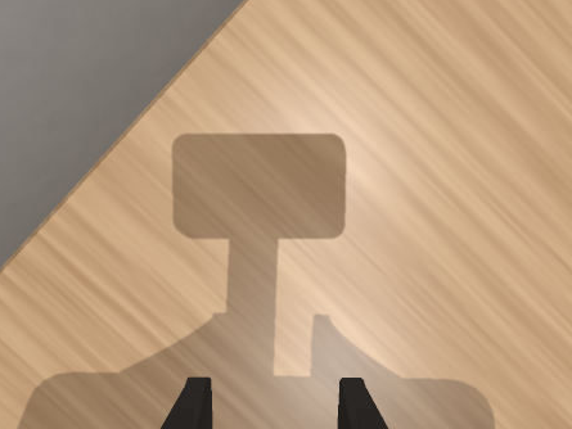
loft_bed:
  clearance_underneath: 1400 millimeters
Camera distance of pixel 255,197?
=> Approx. 155 millimeters.
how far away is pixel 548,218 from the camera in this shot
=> Approx. 154 millimeters.
